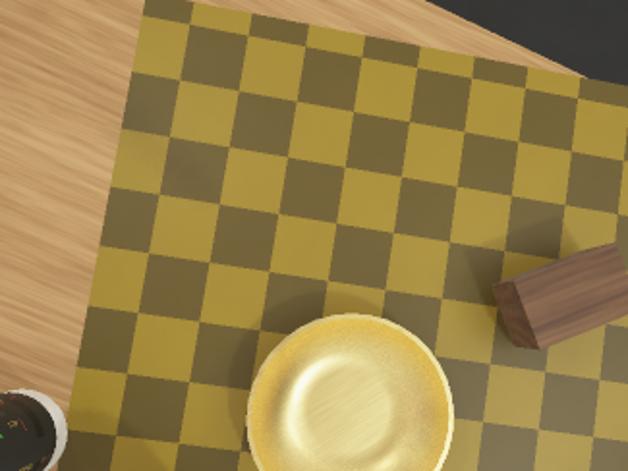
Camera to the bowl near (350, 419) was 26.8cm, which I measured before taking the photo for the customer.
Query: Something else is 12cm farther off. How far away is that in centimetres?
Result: It works out to 38.8cm.
